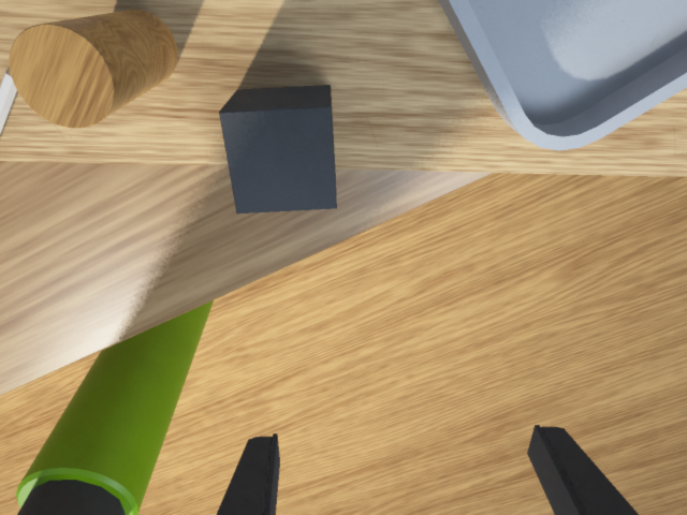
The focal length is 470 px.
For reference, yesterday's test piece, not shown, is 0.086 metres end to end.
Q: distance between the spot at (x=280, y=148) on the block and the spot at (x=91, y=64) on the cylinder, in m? Looks like 0.074 metres.
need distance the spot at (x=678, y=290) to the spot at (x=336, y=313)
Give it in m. It's about 0.931 metres.
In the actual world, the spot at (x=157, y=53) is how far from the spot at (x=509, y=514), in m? 2.046 metres or so.
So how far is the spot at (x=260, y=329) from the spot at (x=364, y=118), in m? Close to 1.135 metres.
